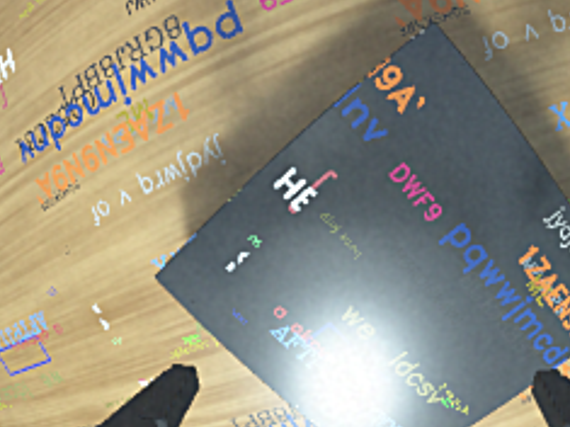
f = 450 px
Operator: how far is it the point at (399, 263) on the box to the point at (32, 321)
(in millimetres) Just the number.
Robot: 211
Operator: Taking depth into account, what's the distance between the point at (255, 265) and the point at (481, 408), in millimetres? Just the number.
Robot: 107
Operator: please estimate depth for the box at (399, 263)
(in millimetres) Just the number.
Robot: 146
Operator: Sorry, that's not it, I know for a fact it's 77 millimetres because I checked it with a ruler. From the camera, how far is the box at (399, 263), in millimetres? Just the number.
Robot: 77
